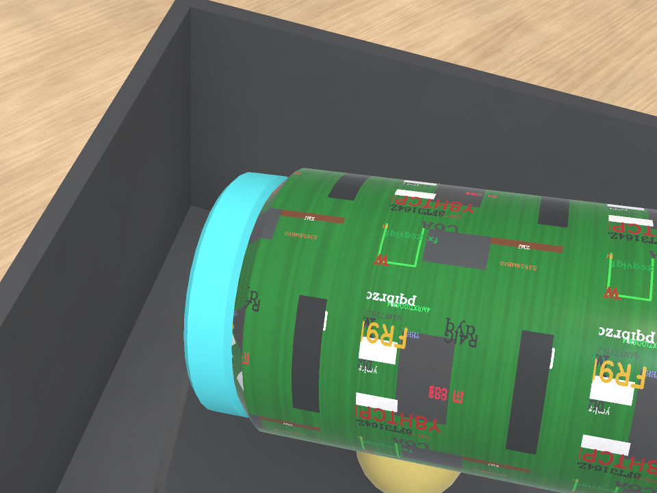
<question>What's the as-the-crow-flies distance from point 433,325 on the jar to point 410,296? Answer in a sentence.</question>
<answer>The Euclidean distance from point 433,325 on the jar to point 410,296 measures 0.009 metres.</answer>
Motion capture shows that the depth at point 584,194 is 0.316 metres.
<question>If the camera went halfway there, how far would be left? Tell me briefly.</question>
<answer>Going by the figure you gave, it's 0.158 metres.</answer>
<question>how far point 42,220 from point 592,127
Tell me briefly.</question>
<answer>Going straight from point 42,220 to point 592,127 covers 0.186 metres.</answer>
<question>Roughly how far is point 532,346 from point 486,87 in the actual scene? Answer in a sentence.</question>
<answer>The vector from point 532,346 to point 486,87 has a length of 0.126 metres.</answer>
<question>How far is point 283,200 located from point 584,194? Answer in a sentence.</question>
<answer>The vector from point 283,200 to point 584,194 has a length of 0.147 metres.</answer>
